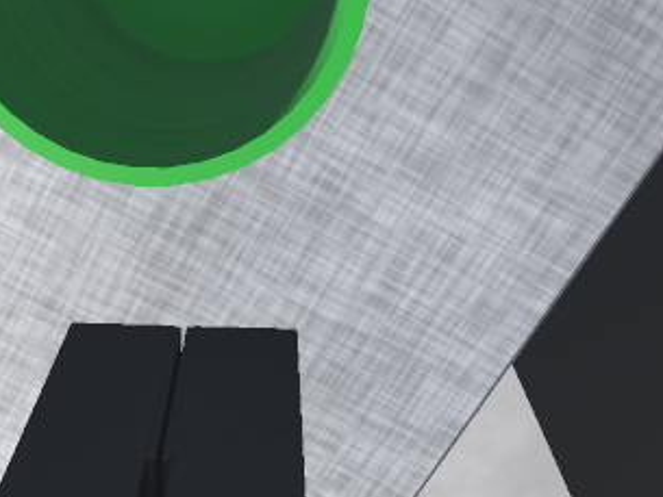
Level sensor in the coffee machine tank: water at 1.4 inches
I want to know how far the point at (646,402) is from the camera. 27 inches
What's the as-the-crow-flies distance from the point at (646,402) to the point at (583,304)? 6 inches
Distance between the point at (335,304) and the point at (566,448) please 22 inches
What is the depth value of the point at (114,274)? 10 inches
